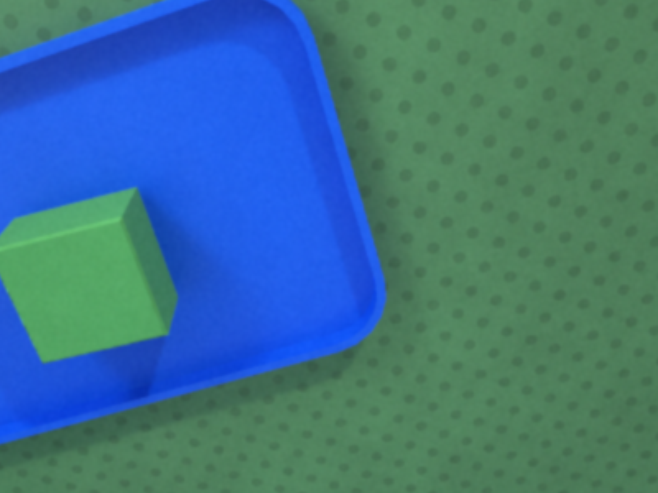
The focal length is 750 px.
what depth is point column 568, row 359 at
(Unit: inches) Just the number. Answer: 14
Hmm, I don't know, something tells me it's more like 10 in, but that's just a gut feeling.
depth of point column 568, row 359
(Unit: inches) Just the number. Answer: 14
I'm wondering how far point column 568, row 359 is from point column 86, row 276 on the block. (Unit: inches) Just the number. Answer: 9
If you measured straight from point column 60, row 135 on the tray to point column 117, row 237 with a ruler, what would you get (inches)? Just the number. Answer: 2
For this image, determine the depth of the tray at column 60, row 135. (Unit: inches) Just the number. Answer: 12
